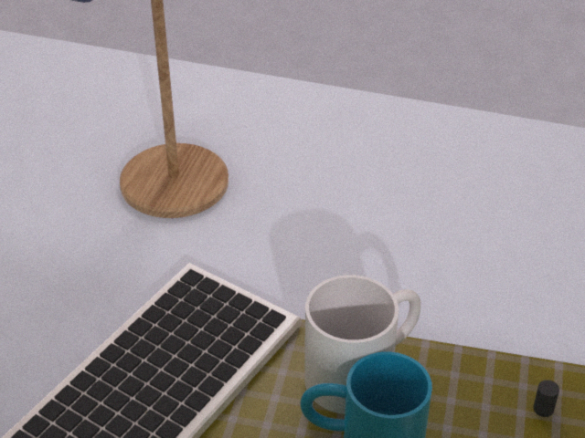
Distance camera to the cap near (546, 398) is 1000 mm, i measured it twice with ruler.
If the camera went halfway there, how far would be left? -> 500 mm
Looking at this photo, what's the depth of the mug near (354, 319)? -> 1053 mm
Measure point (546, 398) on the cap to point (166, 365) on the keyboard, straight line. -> 368 mm
